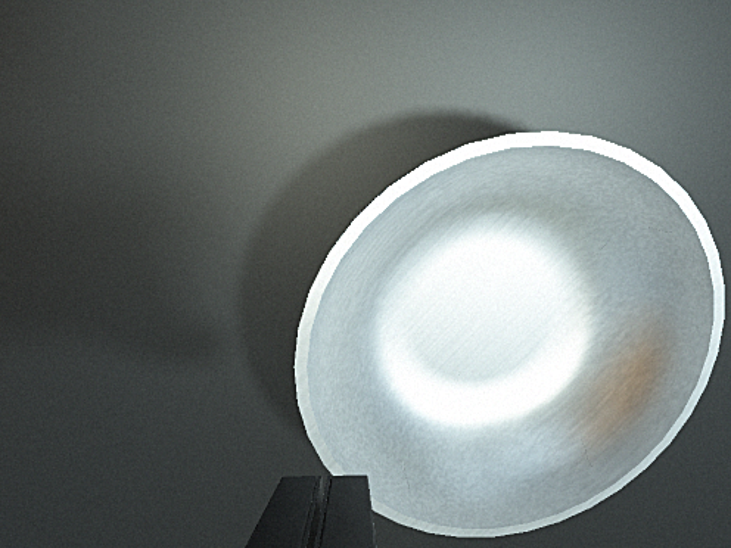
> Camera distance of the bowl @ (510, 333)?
18.1 centimetres
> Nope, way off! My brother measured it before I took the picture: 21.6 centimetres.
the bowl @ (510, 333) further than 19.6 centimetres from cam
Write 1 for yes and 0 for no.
1
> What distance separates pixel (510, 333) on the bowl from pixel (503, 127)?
7.5 centimetres
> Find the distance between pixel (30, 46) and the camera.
16.7 centimetres
